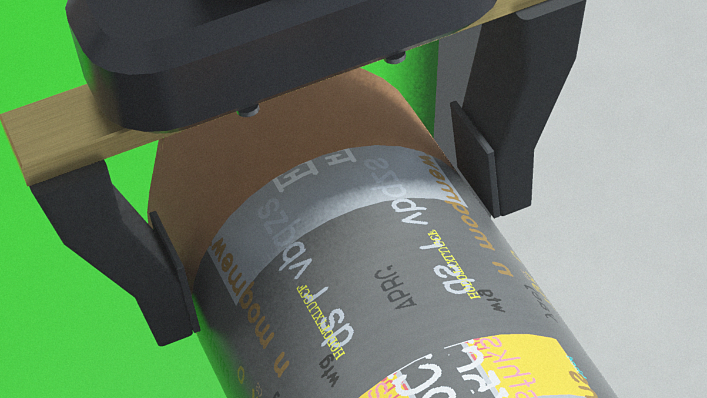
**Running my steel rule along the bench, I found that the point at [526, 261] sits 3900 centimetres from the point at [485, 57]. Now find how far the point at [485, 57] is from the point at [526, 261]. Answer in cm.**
That 3900 centimetres doesn't fit this picture. I'd estimate 146.9 centimetres.

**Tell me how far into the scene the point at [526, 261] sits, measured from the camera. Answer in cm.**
~189.1 centimetres

